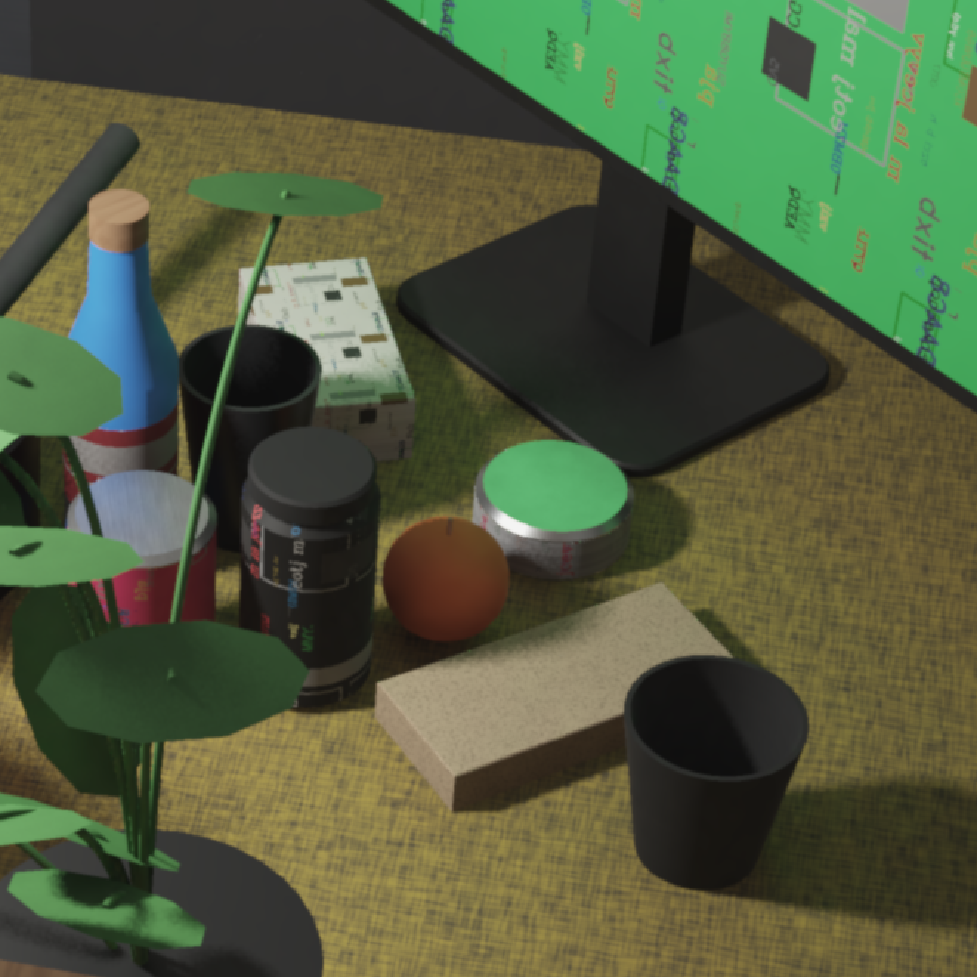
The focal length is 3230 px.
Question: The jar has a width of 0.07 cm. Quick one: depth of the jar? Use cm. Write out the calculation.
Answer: 0.07 cm can't be right, so I'll go by the picture.
Real size: about 6.7 cm
Endpoints: (241, 563), (375, 571)
Size in the image = sqrt((375 - 241)^2 + (571 - 563)^2) = 134 px
Distance = focal length * real size / size in the image = 3230 * 6.7 / 134 = 161.5 cm
